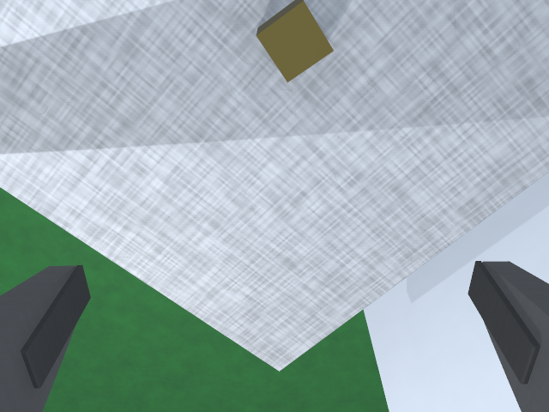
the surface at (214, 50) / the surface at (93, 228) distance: 217 mm
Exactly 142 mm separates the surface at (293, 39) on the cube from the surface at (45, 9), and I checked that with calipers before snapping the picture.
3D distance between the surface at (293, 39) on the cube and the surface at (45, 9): 142 mm
